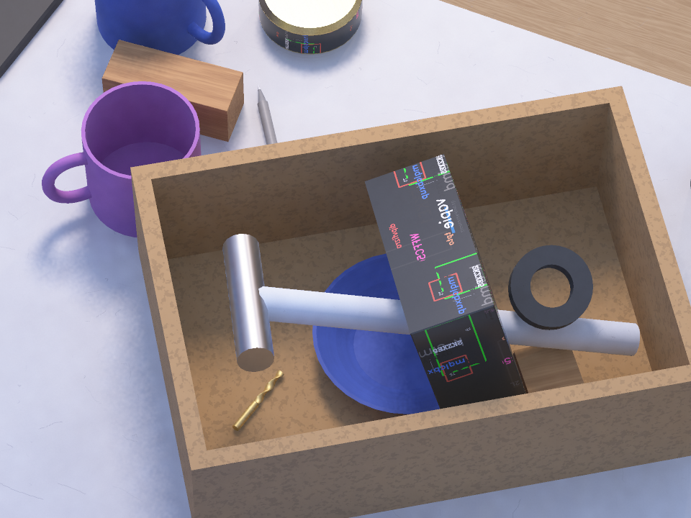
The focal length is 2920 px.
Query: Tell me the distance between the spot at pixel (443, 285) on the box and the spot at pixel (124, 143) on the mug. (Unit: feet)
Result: 1.2 ft
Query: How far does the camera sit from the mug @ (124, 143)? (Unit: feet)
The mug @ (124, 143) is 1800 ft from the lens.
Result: 1800 ft can't be right. It looks like about 7.6 ft.
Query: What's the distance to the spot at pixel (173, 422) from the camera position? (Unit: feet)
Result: 7.2 ft
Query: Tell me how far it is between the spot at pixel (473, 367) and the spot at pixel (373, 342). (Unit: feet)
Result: 0.5 ft
